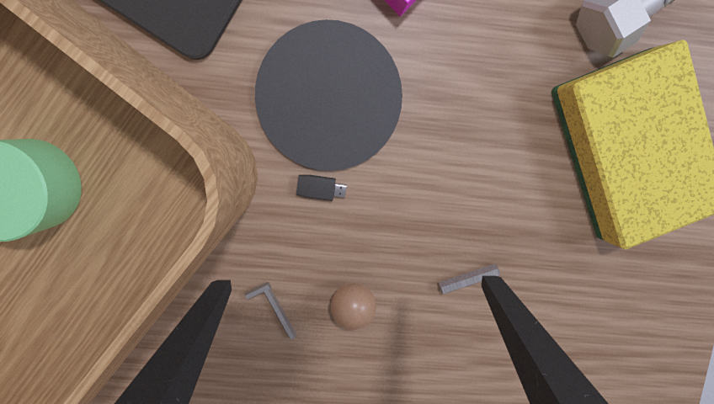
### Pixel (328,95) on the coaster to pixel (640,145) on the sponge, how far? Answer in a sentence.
I get 0.177 m.

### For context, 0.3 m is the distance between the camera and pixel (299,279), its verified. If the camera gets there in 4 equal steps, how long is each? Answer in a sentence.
Going by the figure you gave, it's 0.075 m.

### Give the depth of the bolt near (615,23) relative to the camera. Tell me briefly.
Depth: 0.248 m.

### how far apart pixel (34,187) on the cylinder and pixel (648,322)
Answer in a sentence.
I get 0.409 m.

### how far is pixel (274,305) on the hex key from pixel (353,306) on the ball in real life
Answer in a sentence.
I get 0.058 m.

